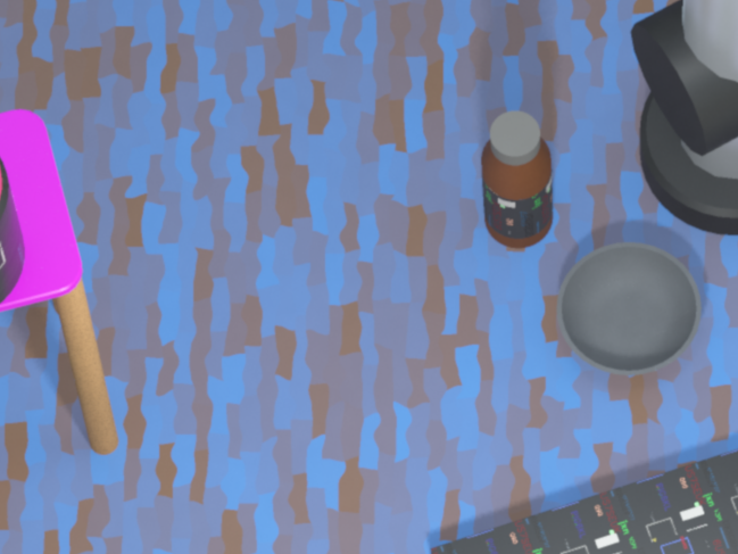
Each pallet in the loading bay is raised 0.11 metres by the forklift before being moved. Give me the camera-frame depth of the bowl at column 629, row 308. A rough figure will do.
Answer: 3.4 metres
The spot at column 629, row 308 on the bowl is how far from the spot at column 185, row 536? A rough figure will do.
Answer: 0.3 metres
